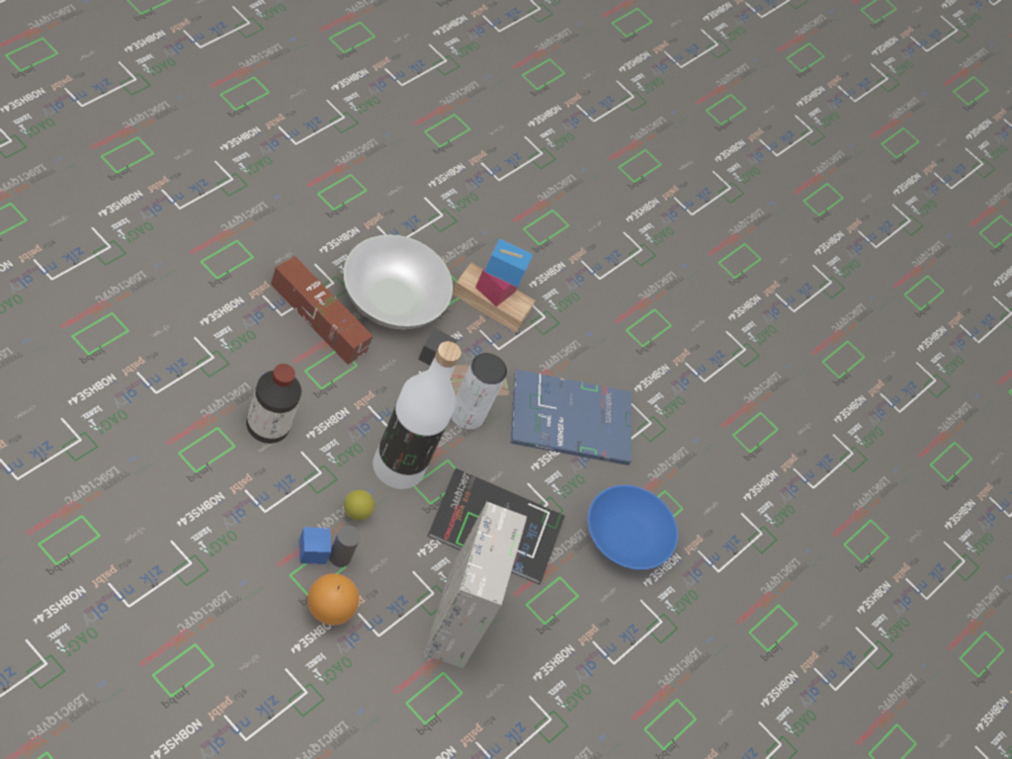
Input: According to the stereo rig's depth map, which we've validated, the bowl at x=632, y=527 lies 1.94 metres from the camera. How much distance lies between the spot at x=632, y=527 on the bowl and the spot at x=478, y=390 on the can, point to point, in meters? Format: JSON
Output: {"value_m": 0.23}
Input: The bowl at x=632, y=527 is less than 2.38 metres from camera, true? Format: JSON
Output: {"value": true}
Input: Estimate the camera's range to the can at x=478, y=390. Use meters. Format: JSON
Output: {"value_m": 1.89}
